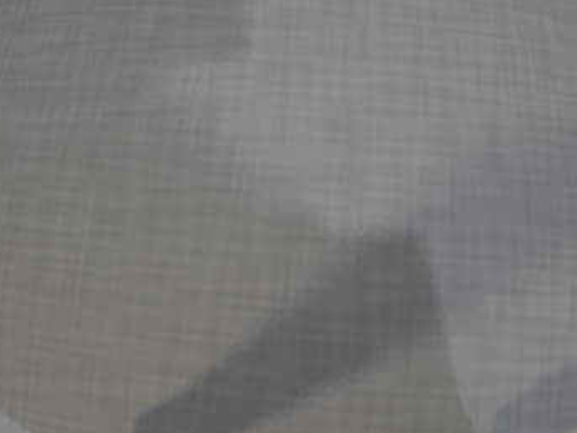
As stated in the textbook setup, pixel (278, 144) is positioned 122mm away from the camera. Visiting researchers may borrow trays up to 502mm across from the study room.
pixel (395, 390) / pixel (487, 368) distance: 20mm.
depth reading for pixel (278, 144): 122mm.
